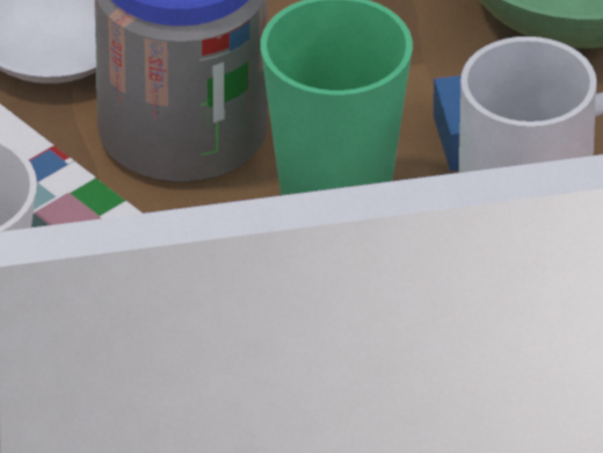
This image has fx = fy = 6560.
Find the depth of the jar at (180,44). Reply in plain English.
Roughly 10.7 feet from the viewpoint.
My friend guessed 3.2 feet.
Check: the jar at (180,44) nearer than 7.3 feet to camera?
no
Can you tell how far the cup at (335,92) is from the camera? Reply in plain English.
I'd estimate 10.5 feet.
